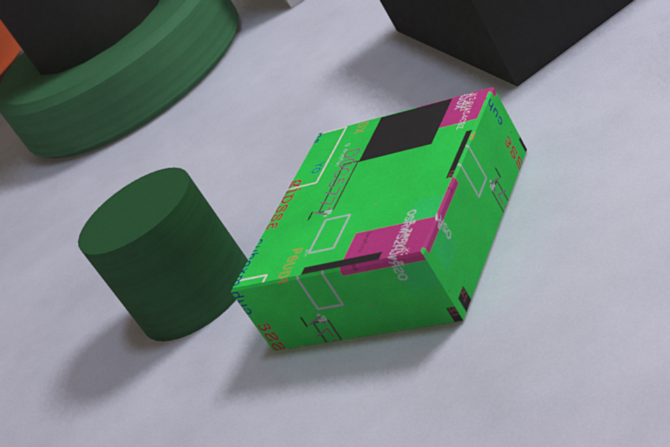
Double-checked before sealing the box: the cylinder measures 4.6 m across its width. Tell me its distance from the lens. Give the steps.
4.6 m can't be right, so I'll go by the picture.
Physical size ≈ 4.6 cm
Edges: (114, 294), (218, 216)
Apparent size = √((218 − 114)² + (294 − 216)²) = 130 px
Focal length ≈ 1330 px
Distance = focal length × physical size / apparent size = 1330 × 4.6 / 130 = 47.1 cm
